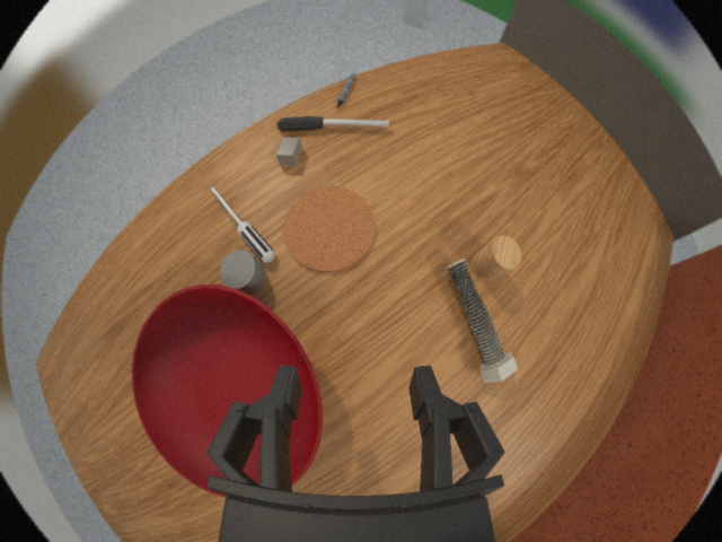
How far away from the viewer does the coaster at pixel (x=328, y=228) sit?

23 cm

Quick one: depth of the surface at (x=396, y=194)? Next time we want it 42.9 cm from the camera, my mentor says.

24.5 cm

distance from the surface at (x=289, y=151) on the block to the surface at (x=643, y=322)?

54.5 cm

